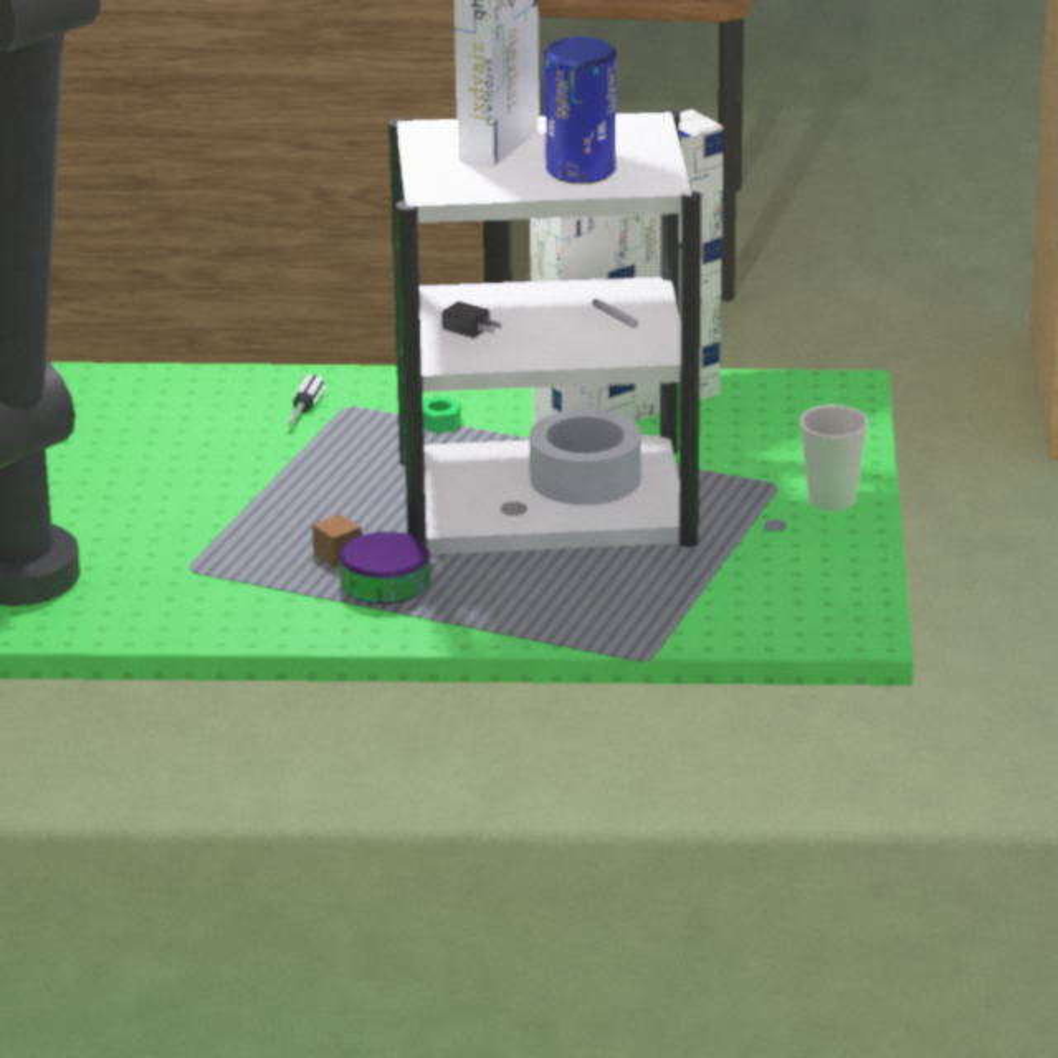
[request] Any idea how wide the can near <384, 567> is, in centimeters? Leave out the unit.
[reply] 8
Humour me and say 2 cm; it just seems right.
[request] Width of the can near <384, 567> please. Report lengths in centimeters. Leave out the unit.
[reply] 8
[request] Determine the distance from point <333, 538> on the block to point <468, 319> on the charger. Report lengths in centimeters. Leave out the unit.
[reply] 24
